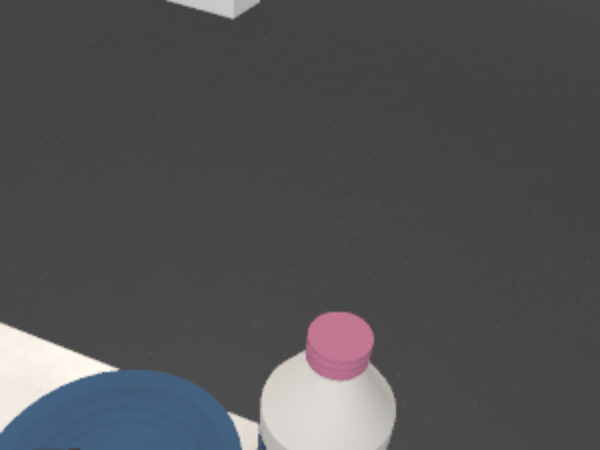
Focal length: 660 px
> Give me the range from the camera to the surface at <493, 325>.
64 inches
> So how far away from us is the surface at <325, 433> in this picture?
11.8 inches
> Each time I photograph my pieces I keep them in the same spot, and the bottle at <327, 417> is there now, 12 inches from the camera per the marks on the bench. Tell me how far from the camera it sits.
12 inches
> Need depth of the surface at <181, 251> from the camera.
70.5 inches
